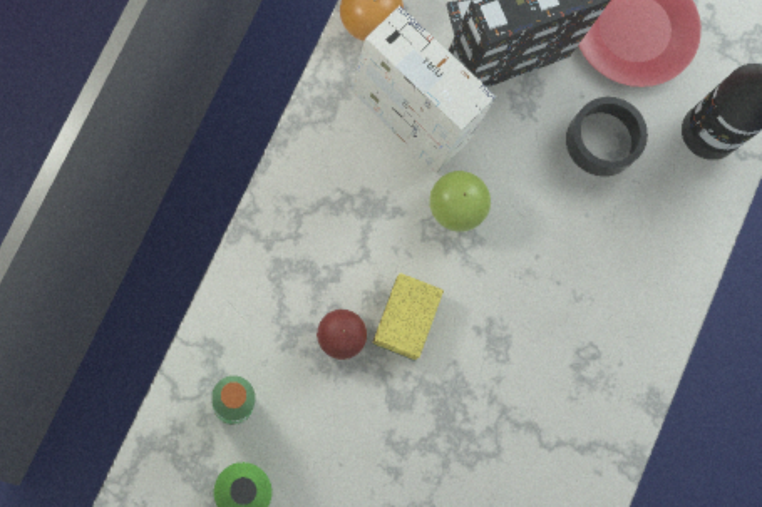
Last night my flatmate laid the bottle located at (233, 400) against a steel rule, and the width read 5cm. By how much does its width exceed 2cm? 3cm
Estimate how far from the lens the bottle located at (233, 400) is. ~180cm
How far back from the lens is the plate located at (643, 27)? ~204cm
